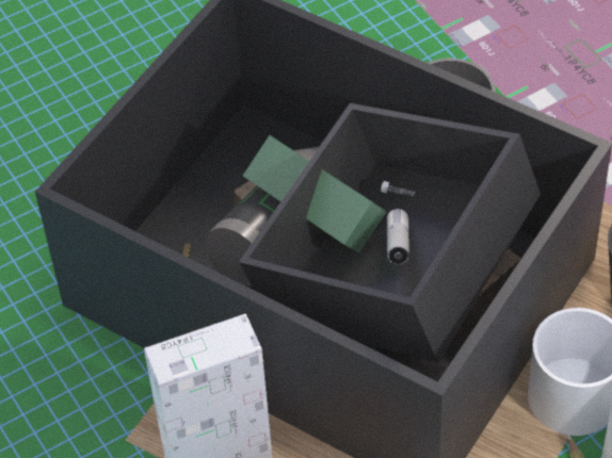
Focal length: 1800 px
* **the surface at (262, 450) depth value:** 5.1 feet.
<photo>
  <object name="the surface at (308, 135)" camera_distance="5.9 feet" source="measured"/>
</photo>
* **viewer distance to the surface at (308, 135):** 5.9 feet.
